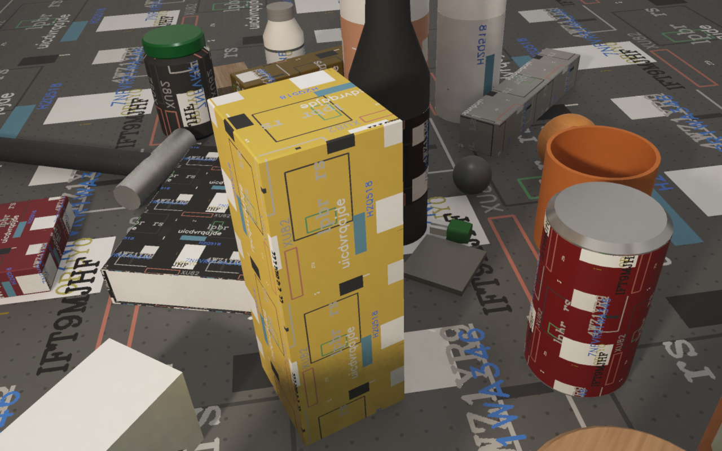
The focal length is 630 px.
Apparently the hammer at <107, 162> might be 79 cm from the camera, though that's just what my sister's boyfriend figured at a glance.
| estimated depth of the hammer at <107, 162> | 61.8 cm |
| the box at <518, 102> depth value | 64.1 cm |
